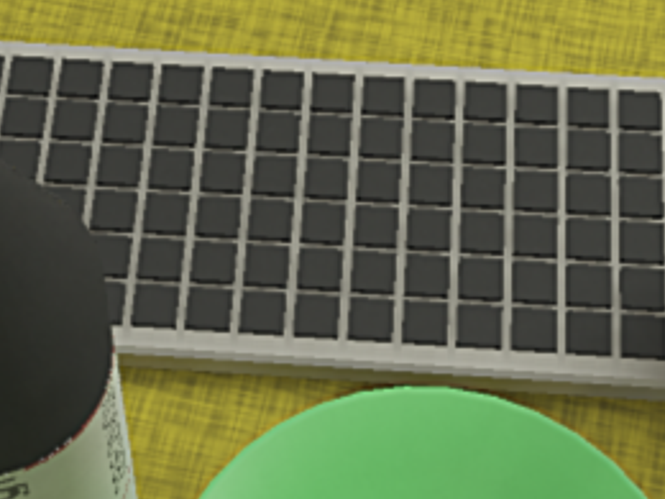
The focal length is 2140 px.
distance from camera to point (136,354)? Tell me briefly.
0.749 m, roughly.

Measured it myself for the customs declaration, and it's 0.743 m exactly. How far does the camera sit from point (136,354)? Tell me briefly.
0.743 m from the camera.

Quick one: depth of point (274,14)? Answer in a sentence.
The depth is 0.832 m.

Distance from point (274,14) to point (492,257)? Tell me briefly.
Straight line: 0.141 m.

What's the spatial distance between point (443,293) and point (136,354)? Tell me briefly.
0.109 m

